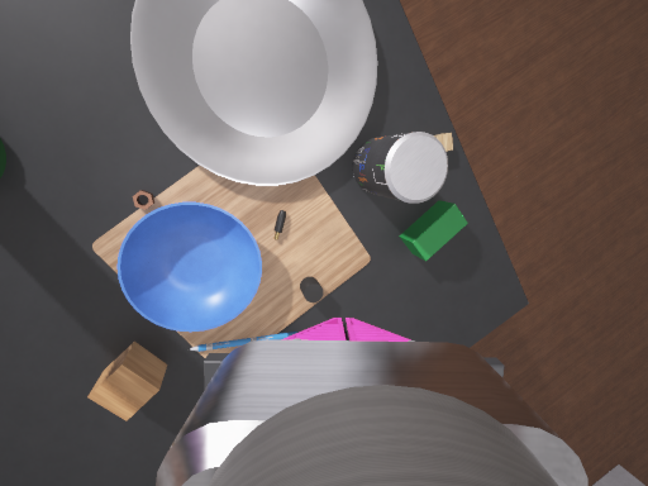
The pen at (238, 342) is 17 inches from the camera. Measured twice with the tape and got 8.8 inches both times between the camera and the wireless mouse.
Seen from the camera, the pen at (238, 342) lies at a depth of 17 inches.
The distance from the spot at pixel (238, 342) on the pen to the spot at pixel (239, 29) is 13.9 inches.
